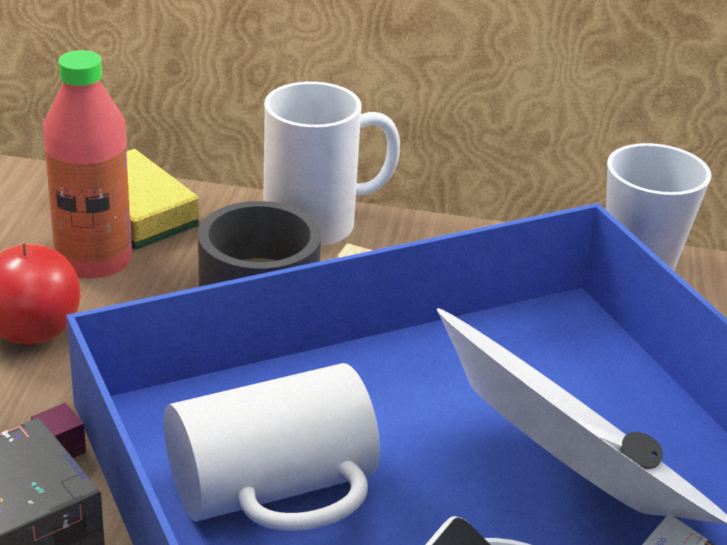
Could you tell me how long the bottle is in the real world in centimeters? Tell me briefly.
17.6 centimeters, roughly.

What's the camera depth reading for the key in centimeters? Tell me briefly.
Somewhere near 85.1 centimeters.

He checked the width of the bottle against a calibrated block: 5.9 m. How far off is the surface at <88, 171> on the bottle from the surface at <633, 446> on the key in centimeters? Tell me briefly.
Approximately 42.4 centimeters.

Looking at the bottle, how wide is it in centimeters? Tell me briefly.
That 5.9 m doesn't fit this picture. I'd estimate 5.9 centimeters.

